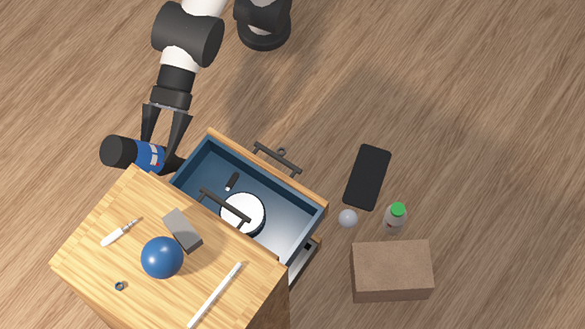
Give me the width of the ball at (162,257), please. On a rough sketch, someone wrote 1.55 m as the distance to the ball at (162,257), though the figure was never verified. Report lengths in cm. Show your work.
Depth ≈ 123.0 cm
Edges: (140, 257), (183, 257)
Span in pixels = 183 - 140 = 43 px
Focal length ≈ 800 px
Actual span = depth × span in pixels / focal length = 123.0 × 43 / 800 = 6.6 cm
